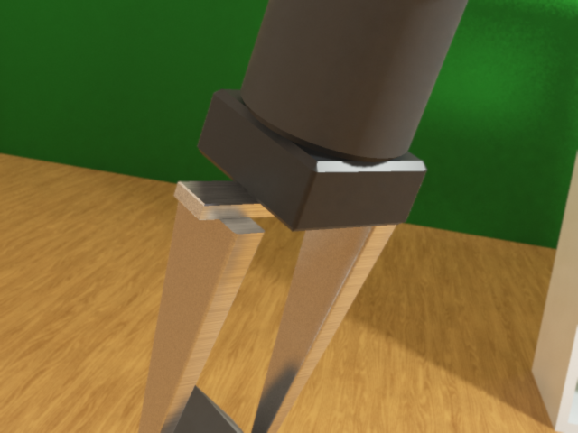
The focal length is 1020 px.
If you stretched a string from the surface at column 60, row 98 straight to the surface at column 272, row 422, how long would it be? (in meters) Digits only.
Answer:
2.939
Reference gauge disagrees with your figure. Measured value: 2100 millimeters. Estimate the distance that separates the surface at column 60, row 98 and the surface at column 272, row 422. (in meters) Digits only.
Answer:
2.1
